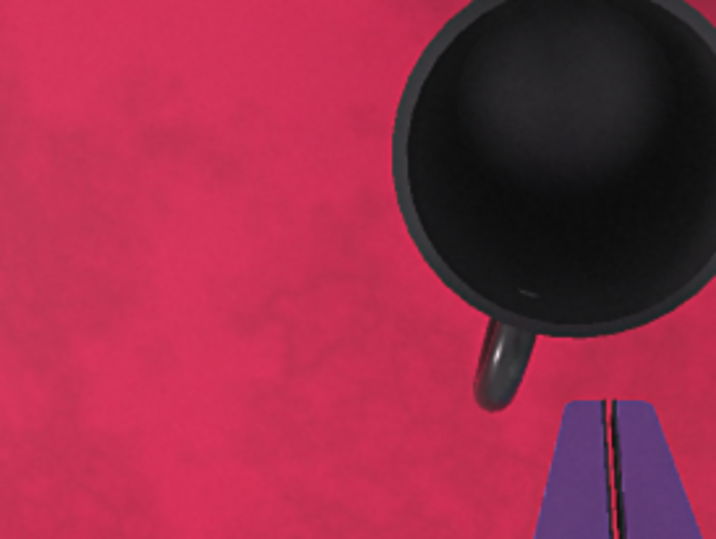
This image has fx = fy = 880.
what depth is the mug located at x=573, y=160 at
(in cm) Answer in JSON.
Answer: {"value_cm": 26.2}
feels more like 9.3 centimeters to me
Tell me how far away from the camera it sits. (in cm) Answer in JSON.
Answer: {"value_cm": 26.2}
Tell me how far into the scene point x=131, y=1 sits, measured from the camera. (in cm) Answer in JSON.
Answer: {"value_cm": 28.1}
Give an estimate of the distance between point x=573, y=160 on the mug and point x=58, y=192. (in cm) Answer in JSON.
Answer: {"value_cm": 16.2}
